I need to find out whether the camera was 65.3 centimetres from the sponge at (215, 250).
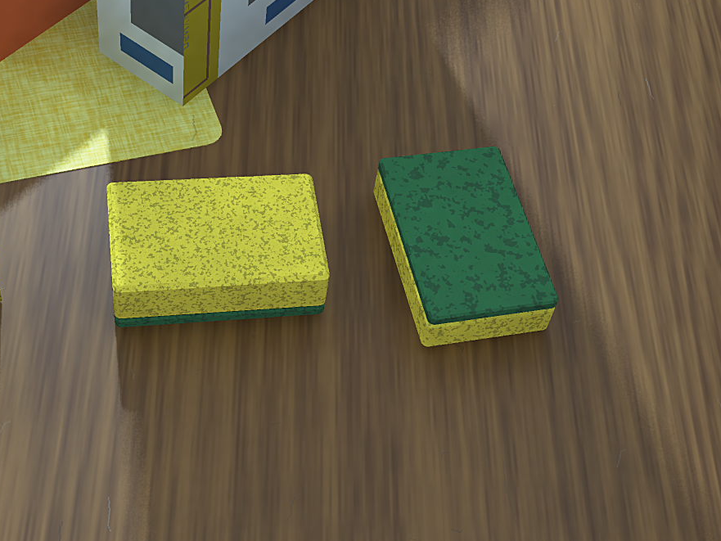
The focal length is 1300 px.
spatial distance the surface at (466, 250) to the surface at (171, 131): 16.5 centimetres
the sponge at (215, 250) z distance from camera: 57.7 centimetres
